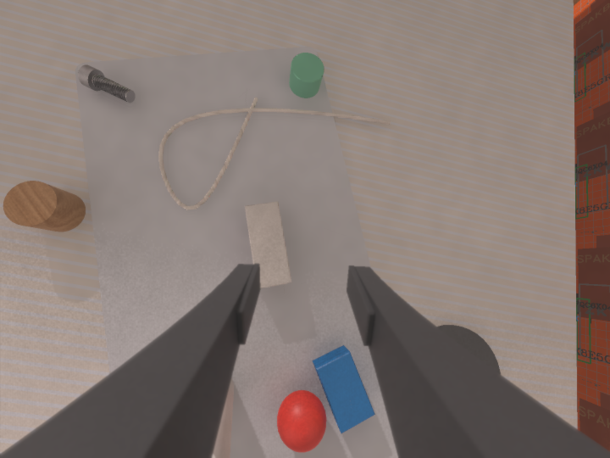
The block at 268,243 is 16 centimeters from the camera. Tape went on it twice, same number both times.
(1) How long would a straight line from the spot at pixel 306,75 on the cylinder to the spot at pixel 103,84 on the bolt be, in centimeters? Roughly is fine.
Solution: About 14 centimeters.
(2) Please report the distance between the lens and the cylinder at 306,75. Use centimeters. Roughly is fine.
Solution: About 18 centimeters.
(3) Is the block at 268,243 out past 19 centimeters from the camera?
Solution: No.
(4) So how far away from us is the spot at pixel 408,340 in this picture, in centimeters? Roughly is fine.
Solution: About 4 centimeters.
